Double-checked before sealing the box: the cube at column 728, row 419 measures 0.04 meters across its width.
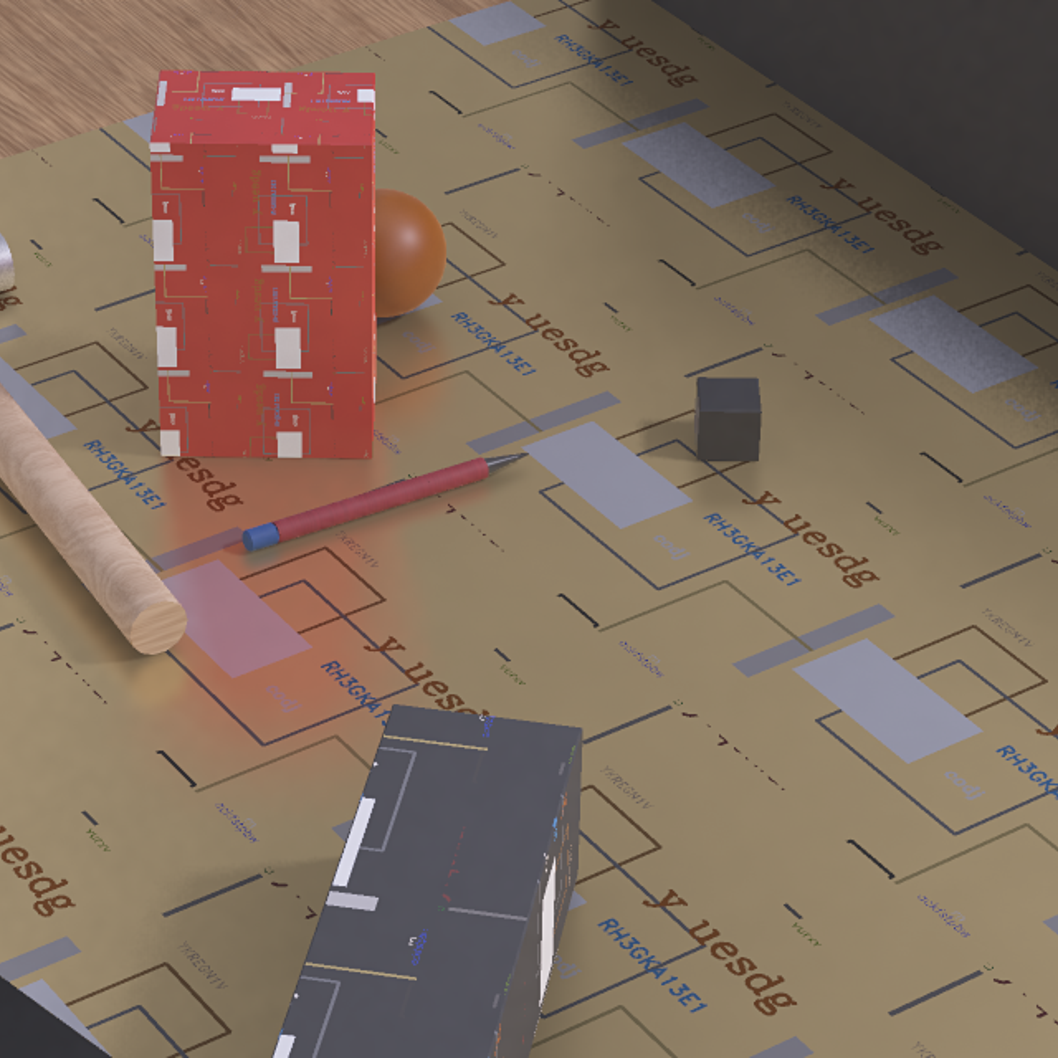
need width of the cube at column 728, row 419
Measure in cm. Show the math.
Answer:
True span ~ 4.0 cm (as stated)
No estimate is needed, so the answer is 4.0 cm.
